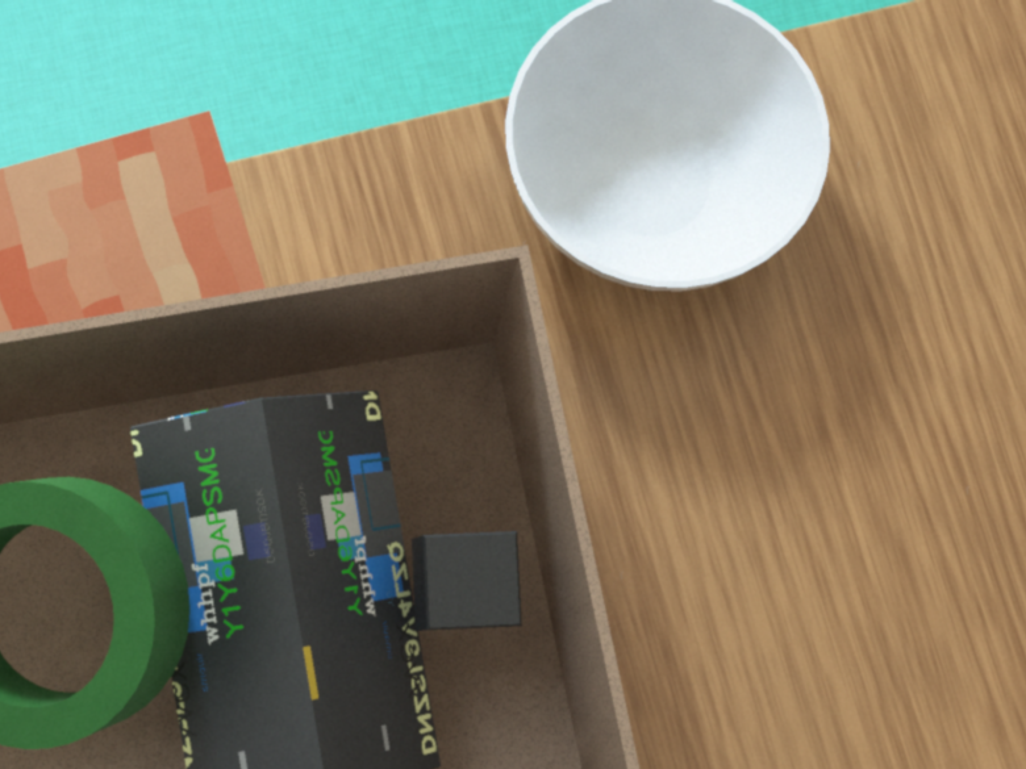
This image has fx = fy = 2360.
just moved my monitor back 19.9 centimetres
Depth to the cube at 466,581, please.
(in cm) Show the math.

Physical size ≈ 4.5 cm
Endpoints: (413, 583), (518, 578)
Size in the image = √((518 - 413)² + (583 - 578)²) = 105 px
Depth = focal length · physical size / size in the image = 2360 · 4.5 / 105 = 101.1 cm
